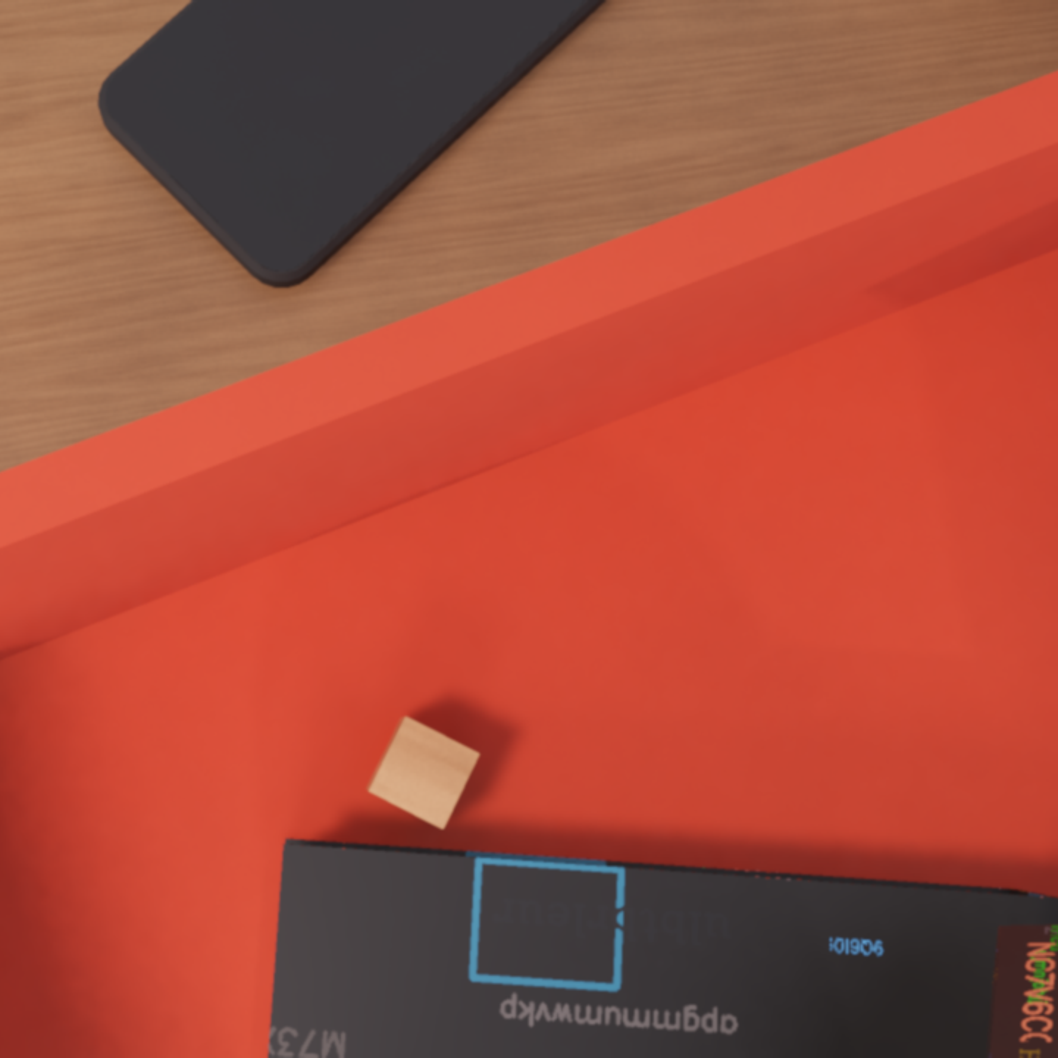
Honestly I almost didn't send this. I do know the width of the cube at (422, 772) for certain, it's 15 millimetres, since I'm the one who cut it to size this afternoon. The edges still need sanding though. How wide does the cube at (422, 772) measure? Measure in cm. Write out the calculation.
Actual size ≈ 1.5 cm (given)
No estimate is needed, so the answer is 1.5 cm.
